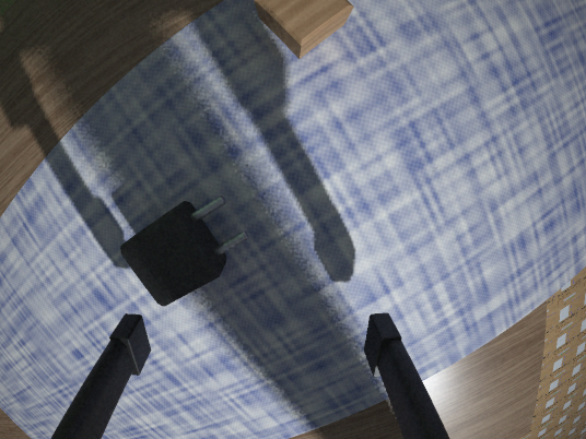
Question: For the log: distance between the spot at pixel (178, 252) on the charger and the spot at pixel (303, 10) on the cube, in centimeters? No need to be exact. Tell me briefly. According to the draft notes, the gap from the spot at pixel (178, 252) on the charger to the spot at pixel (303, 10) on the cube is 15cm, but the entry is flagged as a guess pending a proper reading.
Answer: Close to 11cm.

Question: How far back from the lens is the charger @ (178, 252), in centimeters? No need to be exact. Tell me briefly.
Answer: About 13cm.

